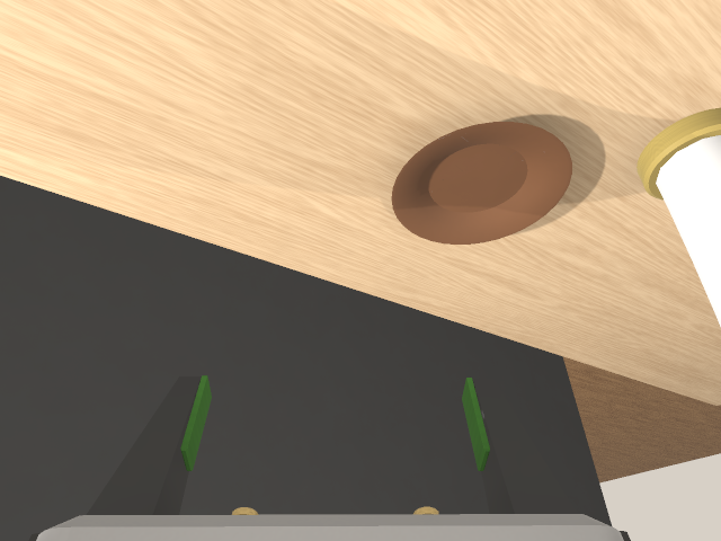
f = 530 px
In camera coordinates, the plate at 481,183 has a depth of 0.463 m.
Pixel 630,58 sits 0.37 m from the camera.
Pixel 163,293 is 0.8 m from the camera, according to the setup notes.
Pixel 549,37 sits 0.353 m from the camera.
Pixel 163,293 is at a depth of 0.8 m.
